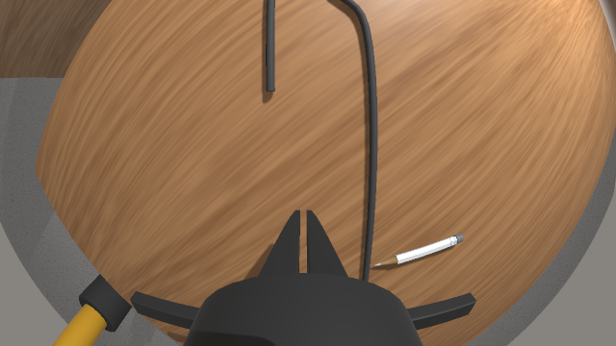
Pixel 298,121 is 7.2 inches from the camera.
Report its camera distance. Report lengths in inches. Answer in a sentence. The camera is 7.2 inches from pixel 298,121.
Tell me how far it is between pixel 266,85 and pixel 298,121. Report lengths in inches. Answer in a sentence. It comes to 1.6 inches.
